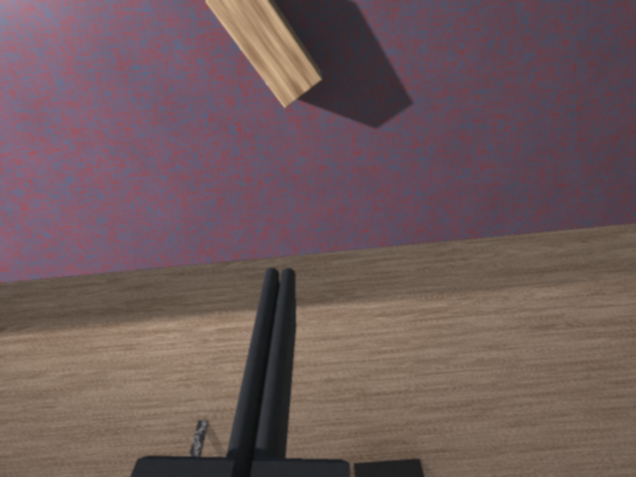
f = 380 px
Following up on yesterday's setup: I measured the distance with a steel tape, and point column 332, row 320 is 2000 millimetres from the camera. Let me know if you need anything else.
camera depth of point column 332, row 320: 2000 millimetres
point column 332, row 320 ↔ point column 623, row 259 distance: 1461 millimetres
